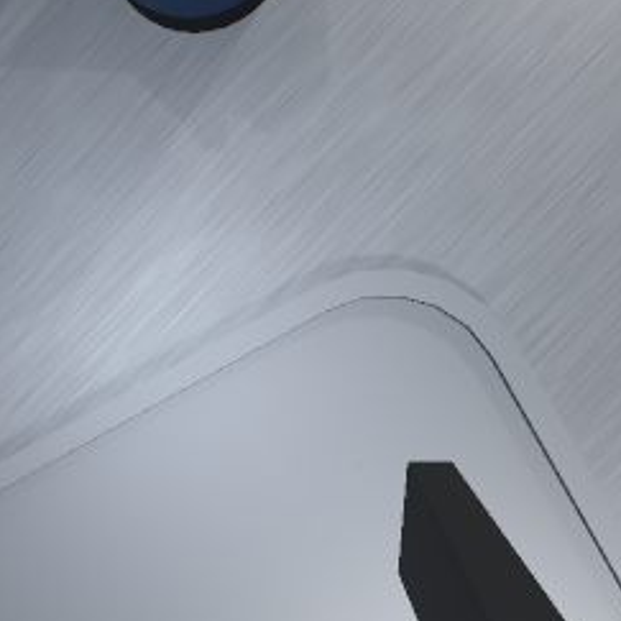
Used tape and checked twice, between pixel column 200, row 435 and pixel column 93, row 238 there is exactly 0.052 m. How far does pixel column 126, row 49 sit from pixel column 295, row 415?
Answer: 0.093 m
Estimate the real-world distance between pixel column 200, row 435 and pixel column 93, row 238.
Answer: That's given as 0.052 m.
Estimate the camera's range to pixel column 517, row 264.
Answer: The depth is 0.249 m.
